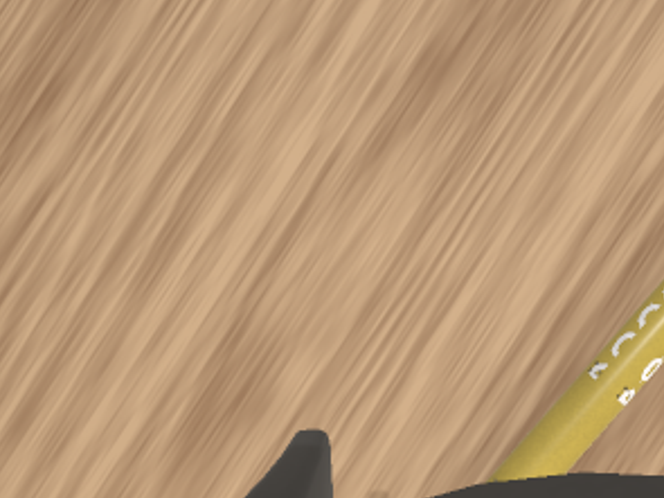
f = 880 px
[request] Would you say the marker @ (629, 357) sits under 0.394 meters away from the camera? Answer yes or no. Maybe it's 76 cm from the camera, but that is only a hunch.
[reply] Yes.
